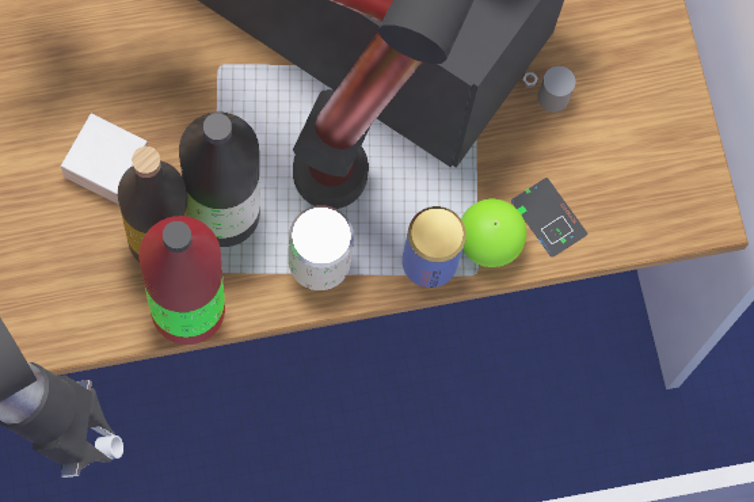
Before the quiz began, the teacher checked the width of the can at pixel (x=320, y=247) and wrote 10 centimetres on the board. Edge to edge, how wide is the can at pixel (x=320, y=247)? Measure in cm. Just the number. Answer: 10
